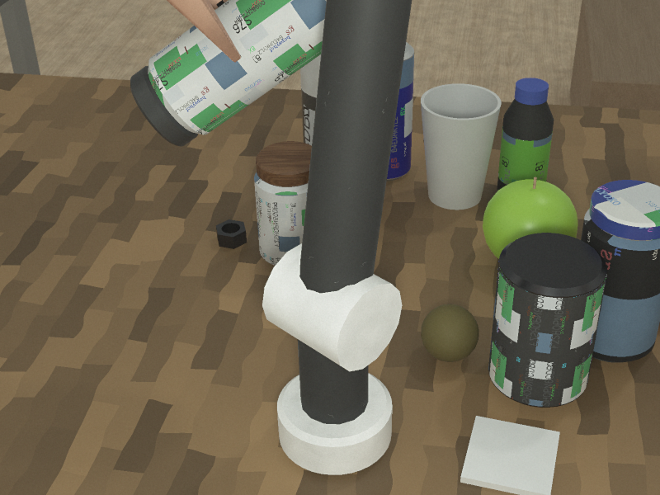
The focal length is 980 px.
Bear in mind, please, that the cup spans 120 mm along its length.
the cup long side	120 mm
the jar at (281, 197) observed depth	821 mm
